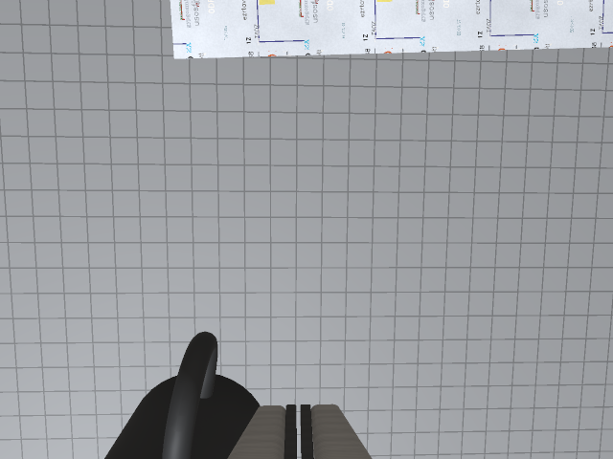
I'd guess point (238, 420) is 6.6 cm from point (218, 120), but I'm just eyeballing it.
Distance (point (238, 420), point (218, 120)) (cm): 13.8
